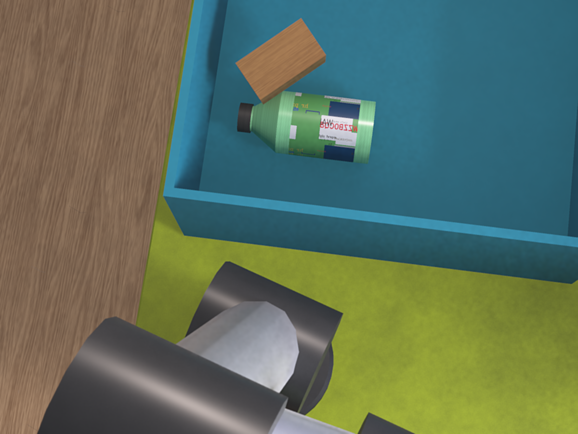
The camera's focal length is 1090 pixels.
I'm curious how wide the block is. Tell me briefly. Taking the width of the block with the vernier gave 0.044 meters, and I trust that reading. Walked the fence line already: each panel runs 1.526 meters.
The block measures 0.044 meters across.
